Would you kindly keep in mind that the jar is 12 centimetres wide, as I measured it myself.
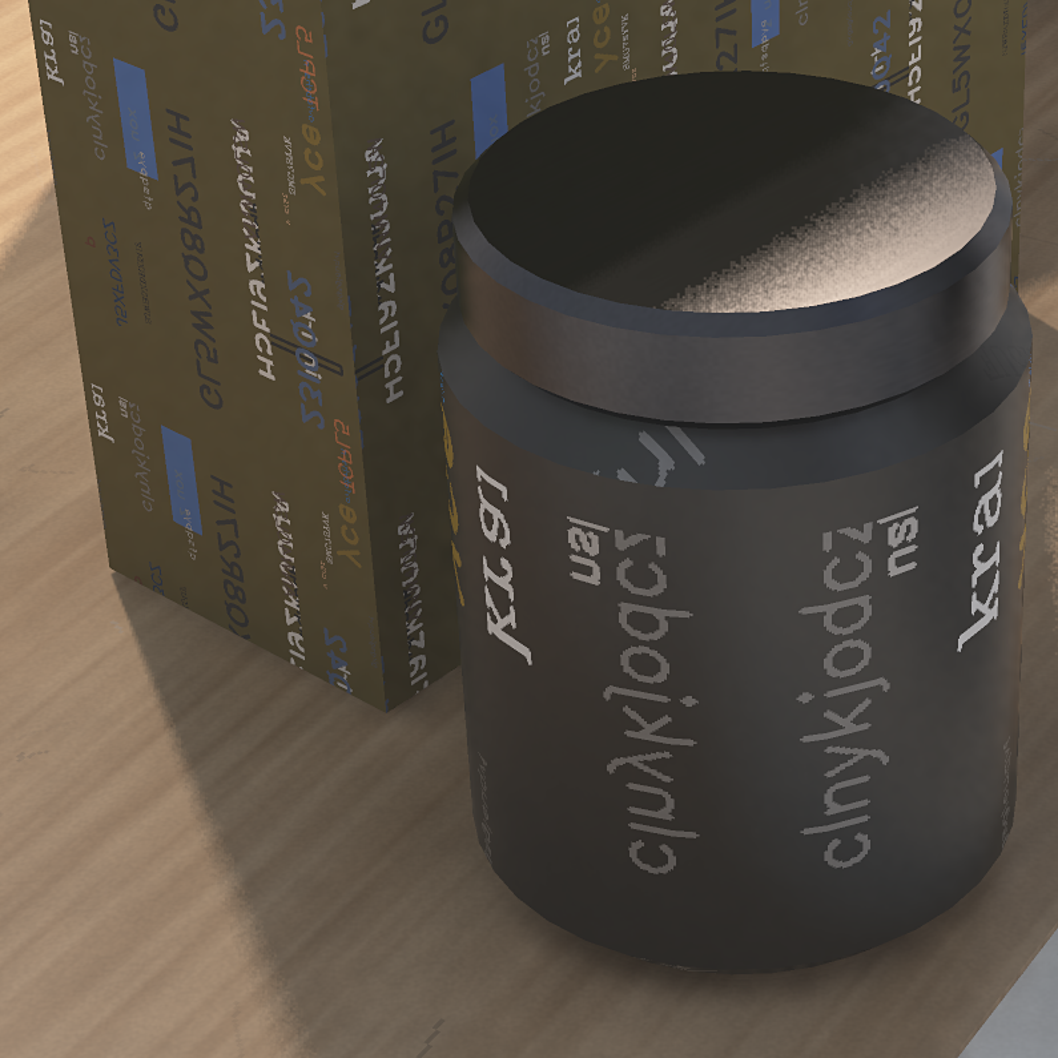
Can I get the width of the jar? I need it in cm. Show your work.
Real span ≈ 12.0 cm (your figure)
Answer: 12.0 cm
